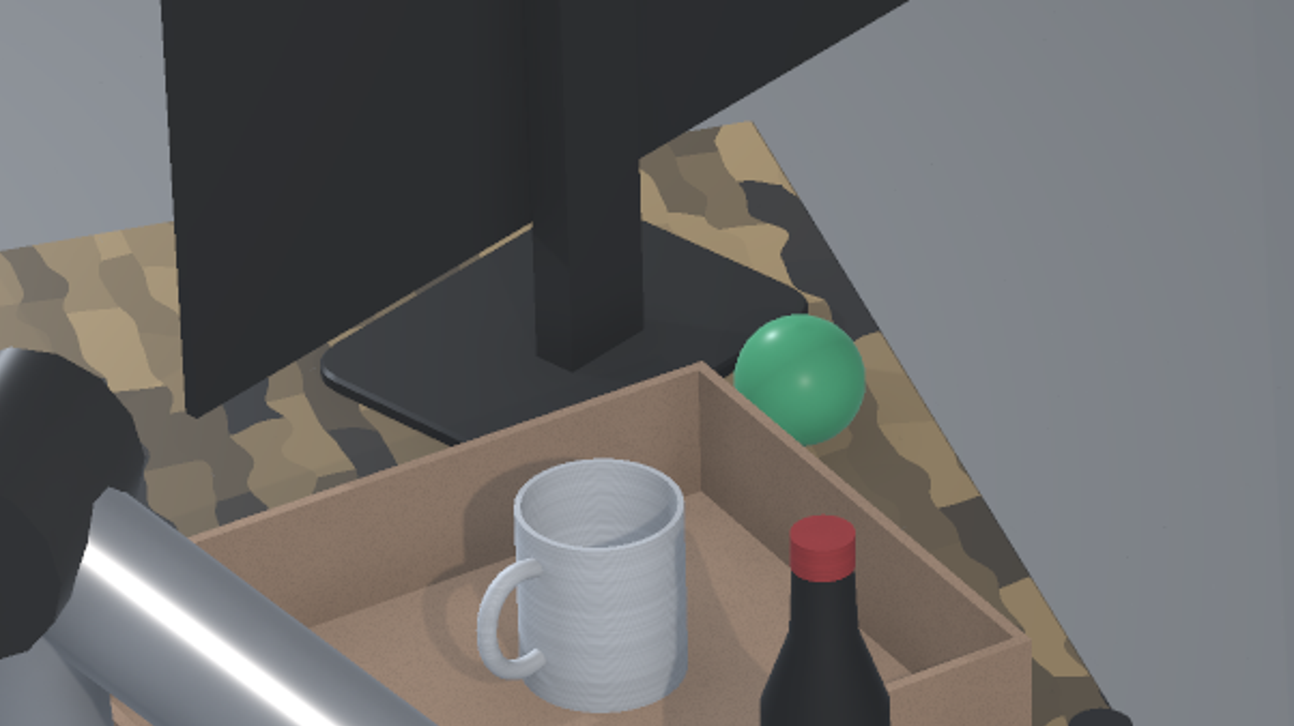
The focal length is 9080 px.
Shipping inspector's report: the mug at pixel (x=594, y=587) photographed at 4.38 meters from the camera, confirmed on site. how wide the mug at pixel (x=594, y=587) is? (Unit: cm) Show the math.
Distance ≈ 438.0 cm, as given
Edge pixels: (491, 586), (684, 586)
Size in pixels = 684 - 491 = 193 px
True size = distance · size in pixels / focal length = 438.0 · 193 / 9080 = 9.3 cm
